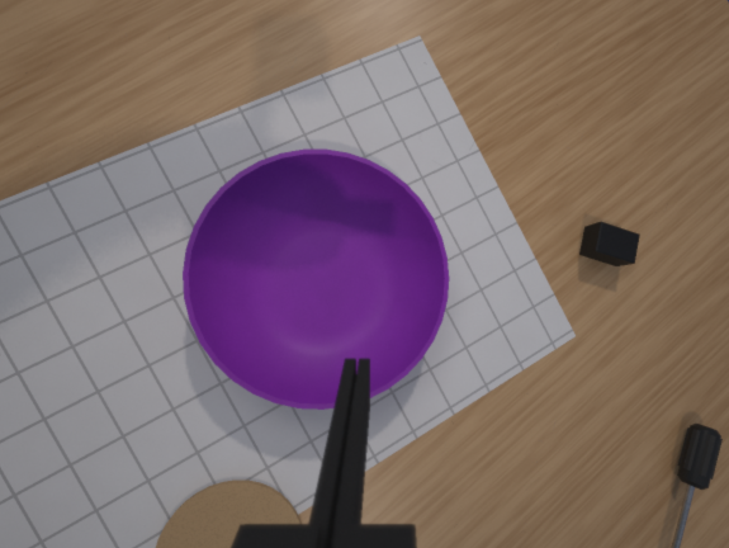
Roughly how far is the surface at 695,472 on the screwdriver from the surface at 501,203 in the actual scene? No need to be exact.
25 cm.

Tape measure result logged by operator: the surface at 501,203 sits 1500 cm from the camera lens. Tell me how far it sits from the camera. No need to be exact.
I think there's been a mix-up: it looks like 28 cm, not 1500 cm.

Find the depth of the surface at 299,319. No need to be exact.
26 cm.

